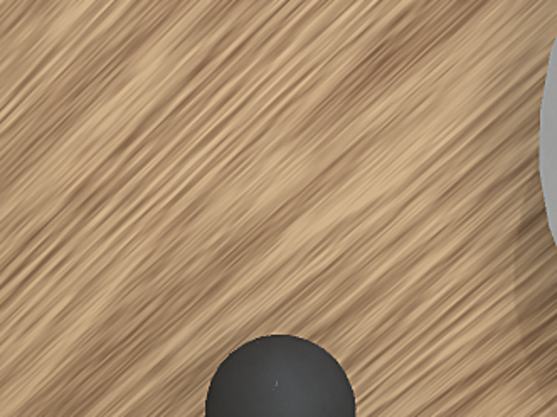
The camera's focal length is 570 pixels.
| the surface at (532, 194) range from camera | 23.5 centimetres |
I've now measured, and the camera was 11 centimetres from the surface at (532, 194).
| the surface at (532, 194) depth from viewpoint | 11 centimetres |
